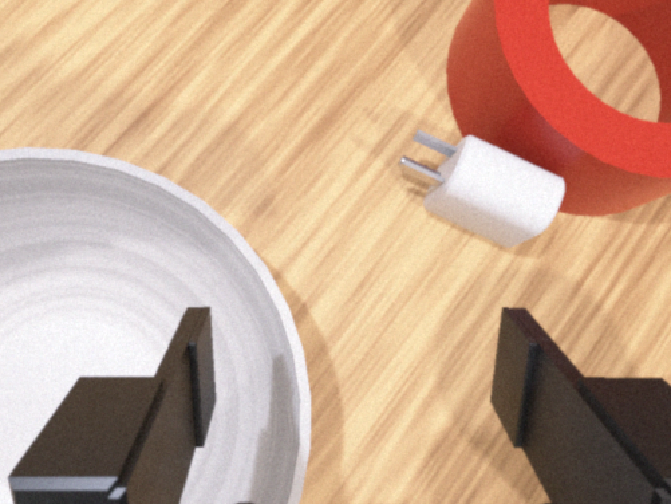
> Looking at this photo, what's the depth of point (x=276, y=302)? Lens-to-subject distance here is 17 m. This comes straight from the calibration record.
17 m can't be right. It looks like about 0.17 m.
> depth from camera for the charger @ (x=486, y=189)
Approx. 0.199 m
